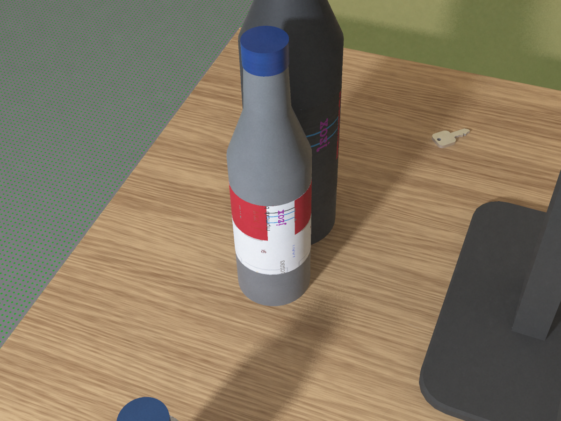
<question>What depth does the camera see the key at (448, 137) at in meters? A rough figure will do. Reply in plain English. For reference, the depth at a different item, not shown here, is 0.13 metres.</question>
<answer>About 0.75 metres from the camera.</answer>
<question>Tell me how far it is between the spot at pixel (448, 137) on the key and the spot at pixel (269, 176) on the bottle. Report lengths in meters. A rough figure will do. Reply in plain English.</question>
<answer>Somewhere around 0.29 metres.</answer>
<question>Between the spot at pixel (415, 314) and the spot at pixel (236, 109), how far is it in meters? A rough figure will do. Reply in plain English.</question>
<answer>Looks like 0.3 metres.</answer>
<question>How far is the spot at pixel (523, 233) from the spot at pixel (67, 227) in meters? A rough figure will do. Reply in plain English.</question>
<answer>Somewhere around 1.22 metres.</answer>
